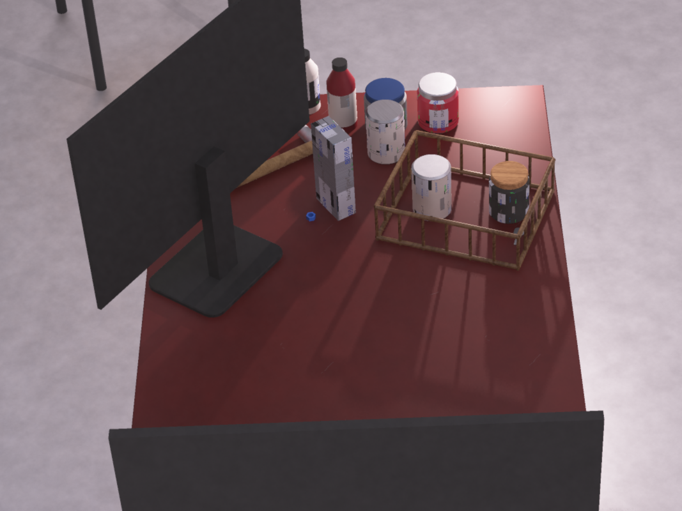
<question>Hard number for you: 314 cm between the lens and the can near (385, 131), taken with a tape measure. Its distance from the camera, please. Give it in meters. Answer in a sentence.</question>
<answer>The range from the camera to the can near (385, 131) is 3.14 metres.</answer>
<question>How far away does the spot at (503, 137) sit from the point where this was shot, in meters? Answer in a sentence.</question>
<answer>The camera depth at the spot at (503, 137) is 3.23 metres.</answer>
